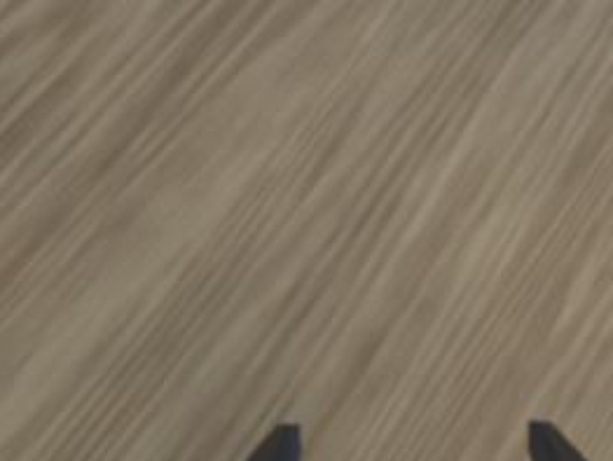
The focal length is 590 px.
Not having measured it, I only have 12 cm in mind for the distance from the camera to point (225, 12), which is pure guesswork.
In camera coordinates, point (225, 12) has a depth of 15 cm.
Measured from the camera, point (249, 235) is 15 cm away.
